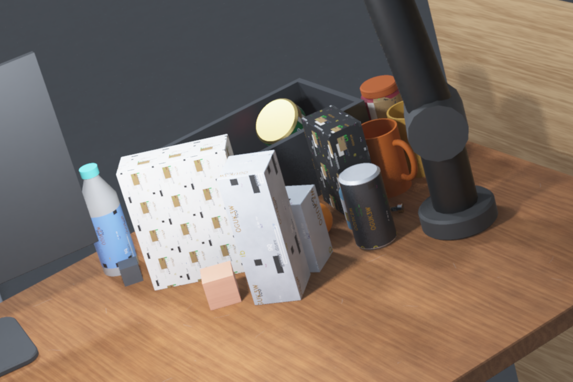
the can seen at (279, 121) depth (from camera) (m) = 2.93
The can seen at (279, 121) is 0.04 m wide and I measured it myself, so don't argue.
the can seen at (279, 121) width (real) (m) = 0.04
